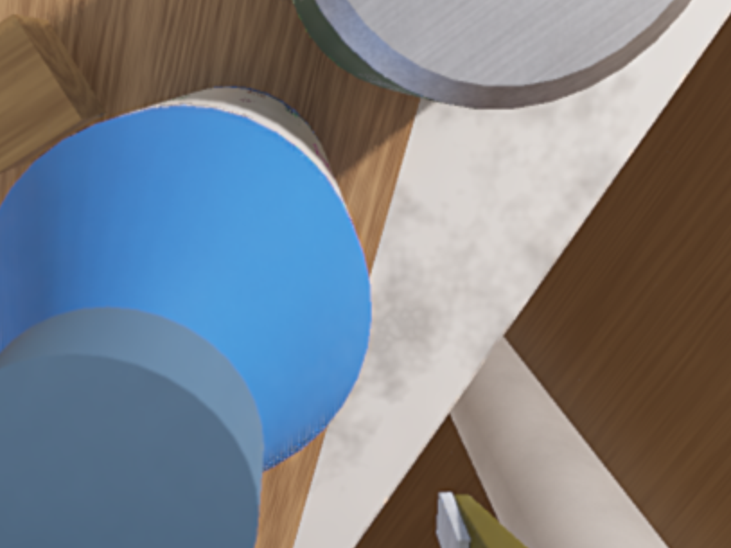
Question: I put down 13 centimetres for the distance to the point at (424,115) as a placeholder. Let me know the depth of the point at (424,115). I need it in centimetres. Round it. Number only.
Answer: 25

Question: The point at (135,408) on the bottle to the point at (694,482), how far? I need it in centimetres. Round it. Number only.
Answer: 52

